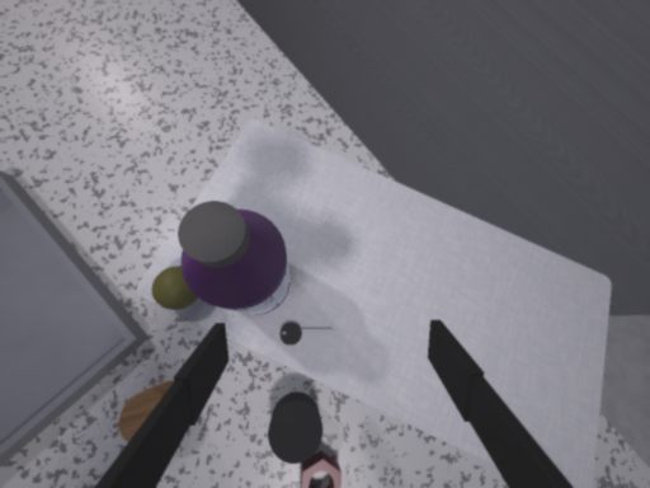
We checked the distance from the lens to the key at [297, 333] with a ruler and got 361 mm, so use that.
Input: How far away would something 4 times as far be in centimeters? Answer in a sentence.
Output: Going by the figure you gave, it's 144.4 cm.
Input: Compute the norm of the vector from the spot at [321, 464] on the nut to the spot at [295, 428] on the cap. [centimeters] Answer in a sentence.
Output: The Euclidean distance from the spot at [321, 464] on the nut to the spot at [295, 428] on the cap measures 5.6 cm.
